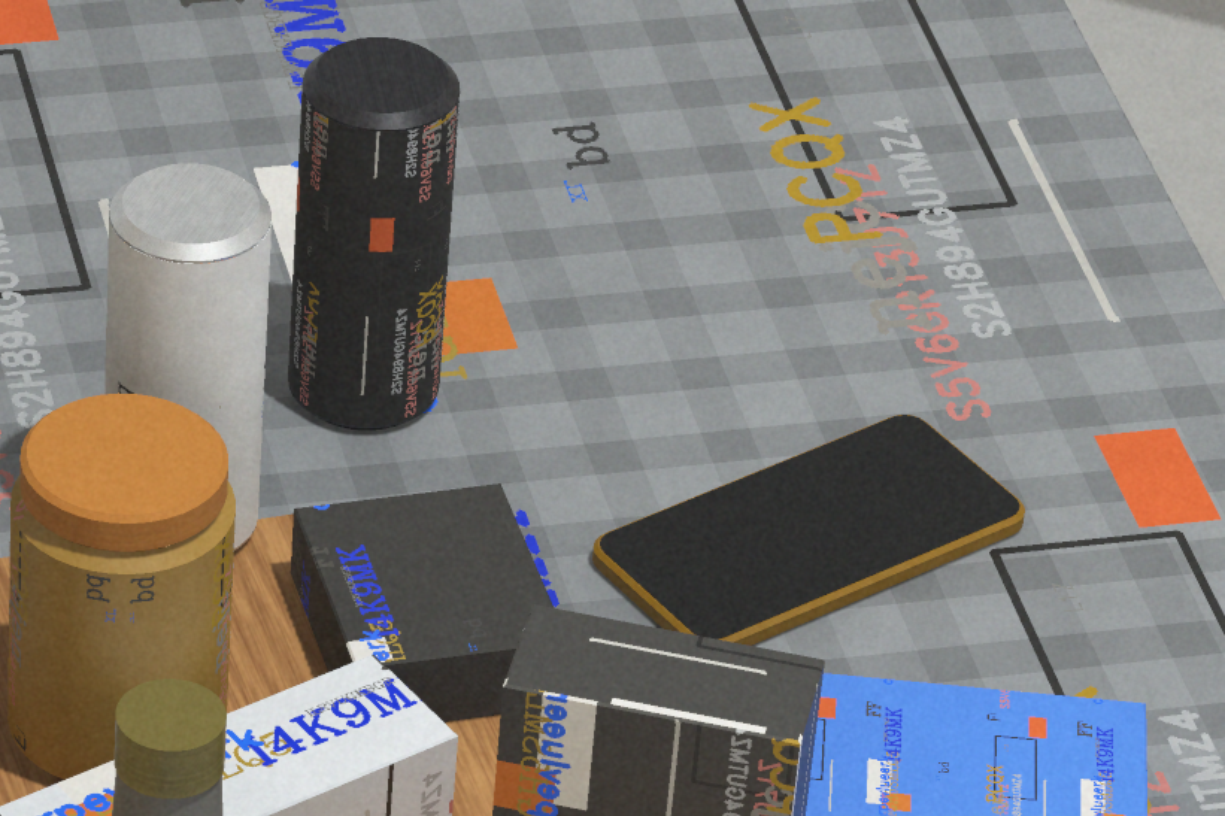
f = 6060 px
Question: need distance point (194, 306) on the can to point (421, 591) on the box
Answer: about 0.12 metres

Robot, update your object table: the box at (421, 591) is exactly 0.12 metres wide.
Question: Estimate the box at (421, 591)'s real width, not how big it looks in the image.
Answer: 0.12 metres

